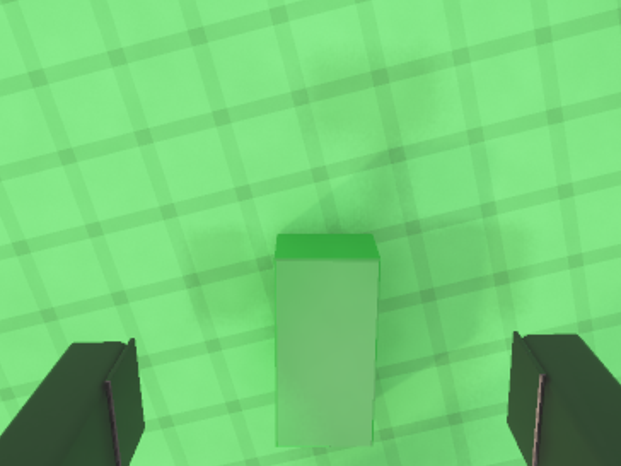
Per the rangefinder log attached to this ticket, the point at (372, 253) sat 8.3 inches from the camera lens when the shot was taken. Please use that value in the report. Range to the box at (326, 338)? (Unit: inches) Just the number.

8.5

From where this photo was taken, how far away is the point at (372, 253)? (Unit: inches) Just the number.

8.3

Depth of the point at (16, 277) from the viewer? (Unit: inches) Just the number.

9.3

